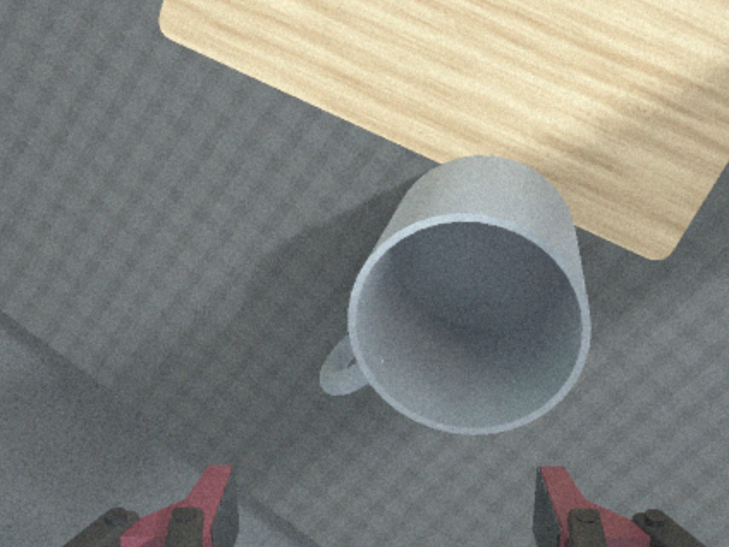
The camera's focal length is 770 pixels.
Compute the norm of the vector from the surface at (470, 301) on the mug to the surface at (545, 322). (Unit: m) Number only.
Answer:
0.043
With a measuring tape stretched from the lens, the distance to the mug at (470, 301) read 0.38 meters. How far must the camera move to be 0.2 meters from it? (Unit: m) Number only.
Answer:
0.18
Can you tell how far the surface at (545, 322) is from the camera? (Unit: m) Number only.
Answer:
0.353
